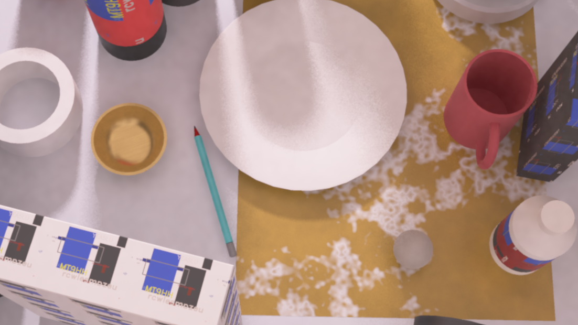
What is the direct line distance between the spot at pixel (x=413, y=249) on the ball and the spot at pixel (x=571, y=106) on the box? 8.3 inches.
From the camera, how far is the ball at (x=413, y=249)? 36.6 inches.
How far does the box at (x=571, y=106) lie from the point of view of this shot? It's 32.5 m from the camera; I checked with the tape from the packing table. 32.5 m can't be right. It looks like about 32.5 inches.
